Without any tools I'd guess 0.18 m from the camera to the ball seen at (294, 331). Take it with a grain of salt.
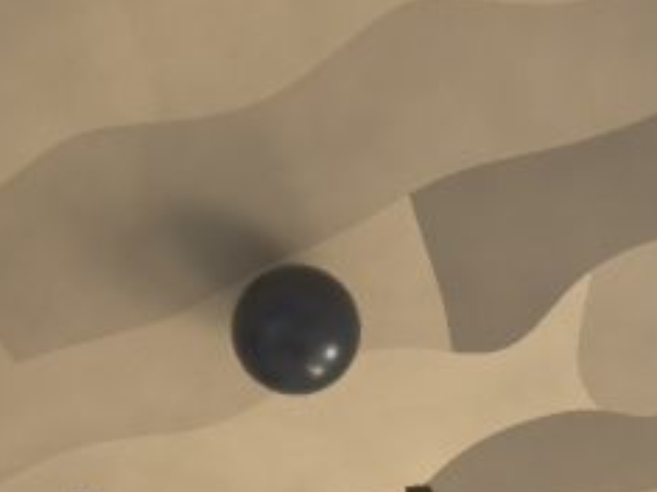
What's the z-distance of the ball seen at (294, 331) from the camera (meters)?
0.202 m
